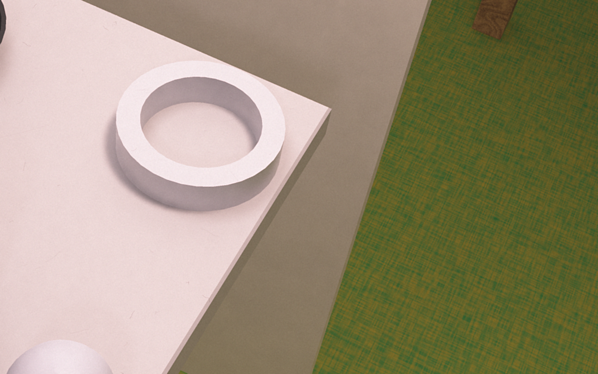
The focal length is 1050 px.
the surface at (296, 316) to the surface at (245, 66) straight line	15.1 in.
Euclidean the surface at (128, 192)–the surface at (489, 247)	46.1 in.
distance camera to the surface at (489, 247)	68 in.
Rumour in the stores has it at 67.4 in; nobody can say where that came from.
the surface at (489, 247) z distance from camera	68 in.
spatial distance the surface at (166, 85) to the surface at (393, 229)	42.8 in.
